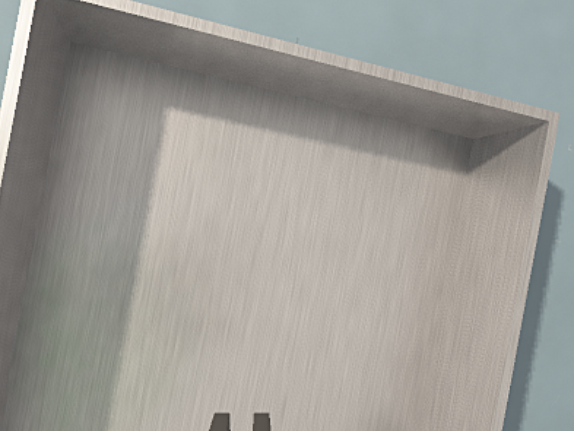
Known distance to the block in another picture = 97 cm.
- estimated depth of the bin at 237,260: 27.4 cm
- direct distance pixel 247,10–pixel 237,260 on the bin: 13.4 cm
